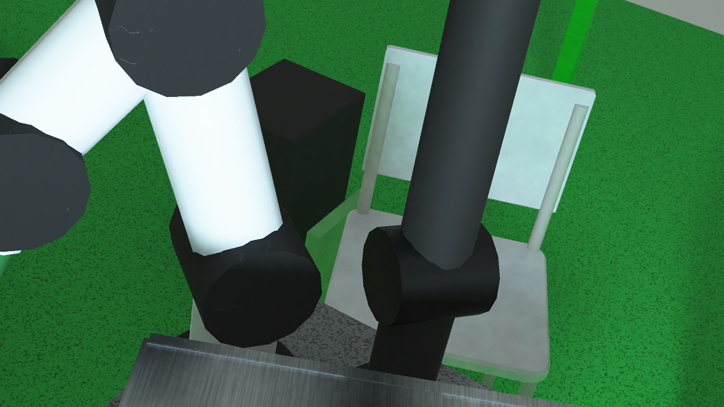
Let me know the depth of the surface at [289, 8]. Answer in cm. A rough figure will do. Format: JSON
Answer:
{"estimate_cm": 407}
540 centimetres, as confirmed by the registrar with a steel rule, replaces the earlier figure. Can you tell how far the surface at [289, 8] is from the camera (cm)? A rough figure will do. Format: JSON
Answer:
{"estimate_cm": 540}
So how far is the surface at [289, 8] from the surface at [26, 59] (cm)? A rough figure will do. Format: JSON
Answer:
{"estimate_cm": 454}
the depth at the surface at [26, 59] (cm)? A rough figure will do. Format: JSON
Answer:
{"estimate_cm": 95}
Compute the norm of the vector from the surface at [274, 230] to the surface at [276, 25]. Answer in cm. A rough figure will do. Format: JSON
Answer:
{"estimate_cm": 421}
